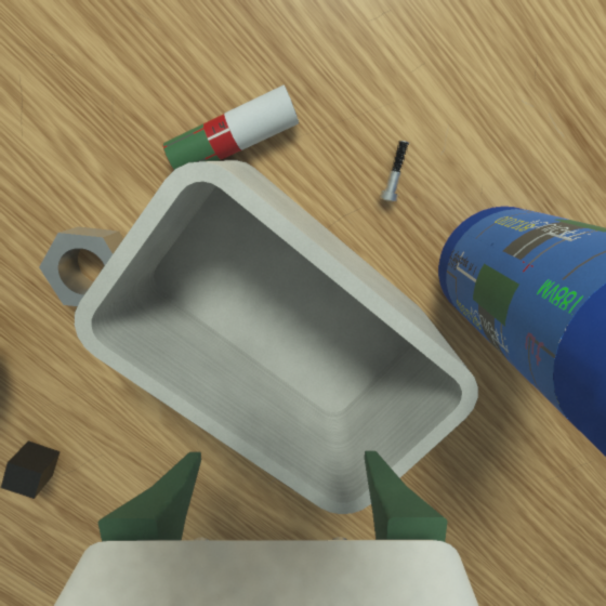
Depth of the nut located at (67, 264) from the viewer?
23.1 cm

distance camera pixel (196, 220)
23.1 cm

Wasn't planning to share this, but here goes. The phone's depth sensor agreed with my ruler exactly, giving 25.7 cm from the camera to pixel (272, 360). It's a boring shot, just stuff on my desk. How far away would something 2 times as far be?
51.4 cm

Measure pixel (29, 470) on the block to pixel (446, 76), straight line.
32.1 cm

